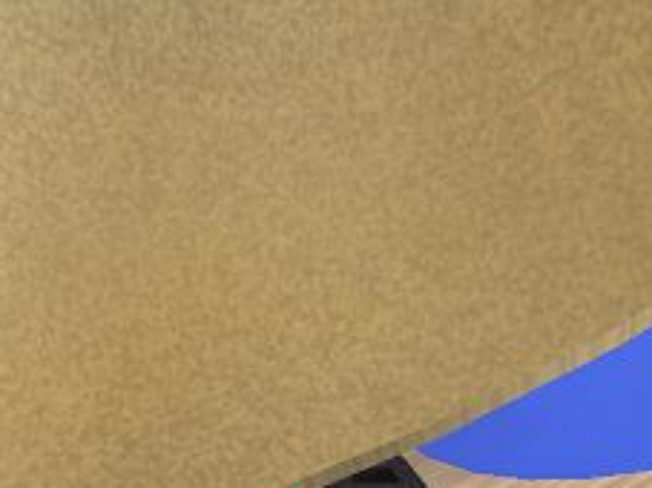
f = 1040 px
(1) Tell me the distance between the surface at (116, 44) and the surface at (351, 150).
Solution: Approximately 0.025m.
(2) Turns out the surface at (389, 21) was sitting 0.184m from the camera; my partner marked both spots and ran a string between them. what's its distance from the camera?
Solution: 0.184m from the camera.
